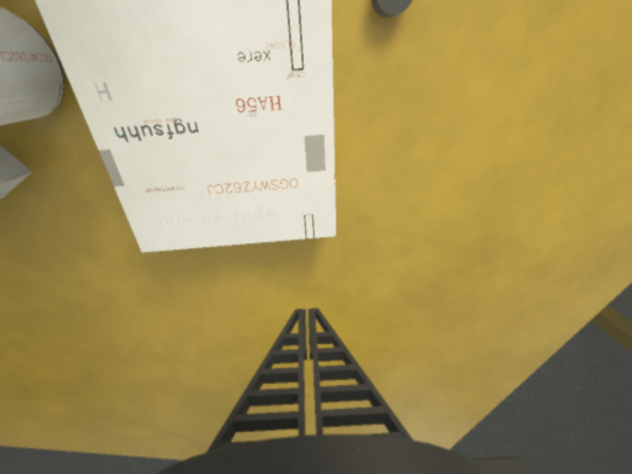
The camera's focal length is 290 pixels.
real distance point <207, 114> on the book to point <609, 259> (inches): 14
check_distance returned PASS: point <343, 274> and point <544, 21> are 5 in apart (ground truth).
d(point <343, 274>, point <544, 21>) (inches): 5
